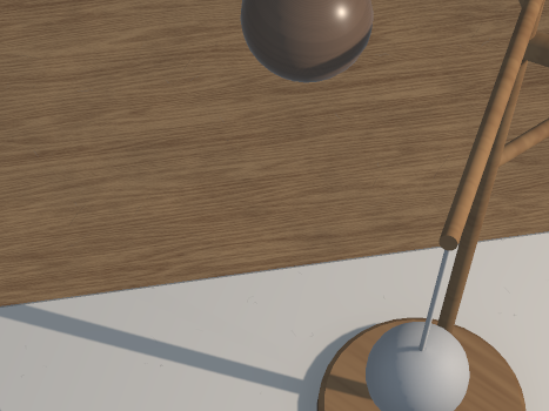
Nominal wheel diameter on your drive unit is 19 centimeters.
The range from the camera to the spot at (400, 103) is 285 centimeters.
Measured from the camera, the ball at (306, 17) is 133 centimeters away.
